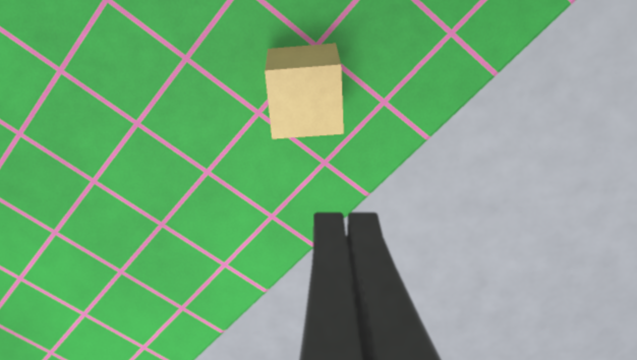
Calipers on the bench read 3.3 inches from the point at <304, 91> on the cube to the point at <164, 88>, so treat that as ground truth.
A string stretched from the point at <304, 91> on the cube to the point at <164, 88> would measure 3.3 inches.
